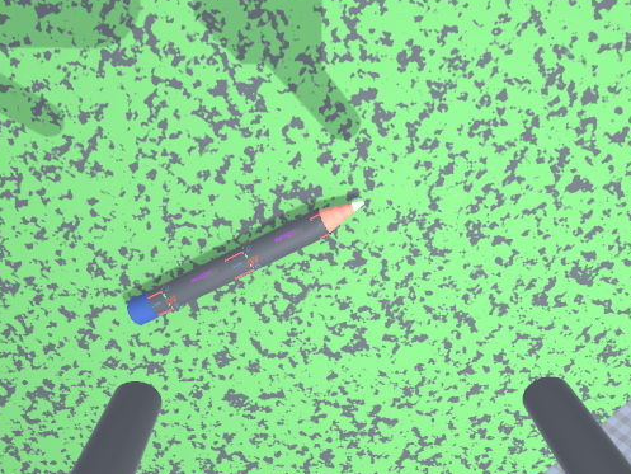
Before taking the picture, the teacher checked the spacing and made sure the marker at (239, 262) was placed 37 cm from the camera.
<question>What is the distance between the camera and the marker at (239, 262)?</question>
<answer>It's 37 cm away.</answer>
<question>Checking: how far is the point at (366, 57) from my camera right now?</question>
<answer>34.2 cm.</answer>
